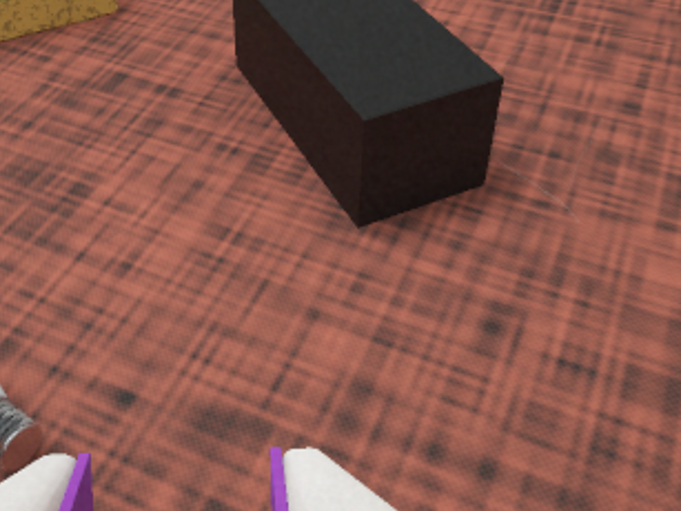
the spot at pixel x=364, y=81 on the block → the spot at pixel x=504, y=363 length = 0.081 meters
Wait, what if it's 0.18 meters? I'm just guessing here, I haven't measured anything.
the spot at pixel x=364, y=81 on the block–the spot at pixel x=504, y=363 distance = 0.081 meters
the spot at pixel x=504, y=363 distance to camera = 0.221 meters
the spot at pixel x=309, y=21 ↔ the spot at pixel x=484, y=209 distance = 0.076 meters
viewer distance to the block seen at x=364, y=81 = 0.232 meters
